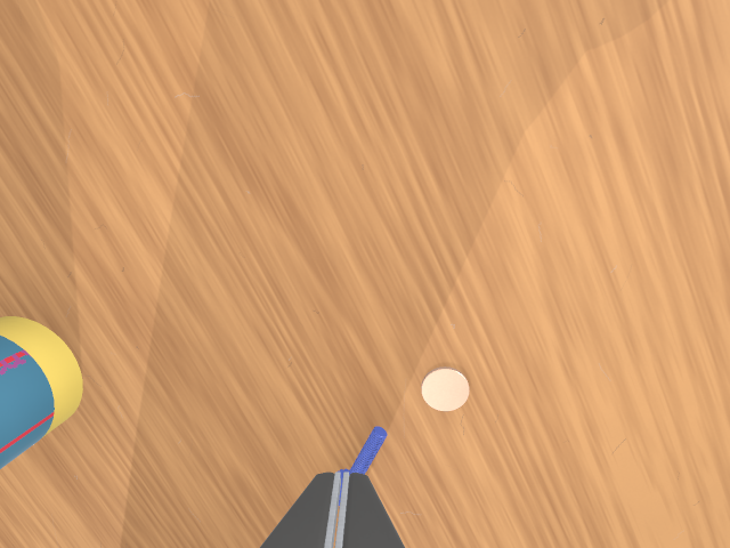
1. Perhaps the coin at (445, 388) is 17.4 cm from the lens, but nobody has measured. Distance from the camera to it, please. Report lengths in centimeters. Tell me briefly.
In camera coordinates, the coin at (445, 388) has a depth of 15.9 cm.
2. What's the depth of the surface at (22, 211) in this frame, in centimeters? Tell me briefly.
The z-distance from the camera to the surface at (22, 211) is 16.1 cm.
